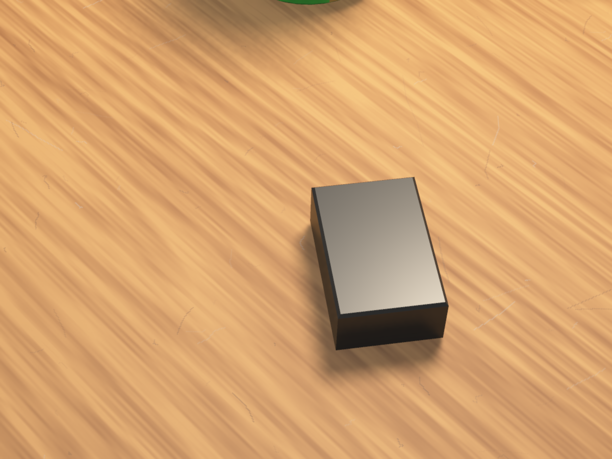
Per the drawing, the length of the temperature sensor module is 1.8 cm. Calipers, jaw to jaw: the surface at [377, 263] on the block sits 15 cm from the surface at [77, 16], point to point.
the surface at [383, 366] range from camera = 36.3 cm
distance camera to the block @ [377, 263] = 36.3 cm
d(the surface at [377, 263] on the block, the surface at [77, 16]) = 15 cm
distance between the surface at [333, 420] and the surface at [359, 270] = 4.1 cm
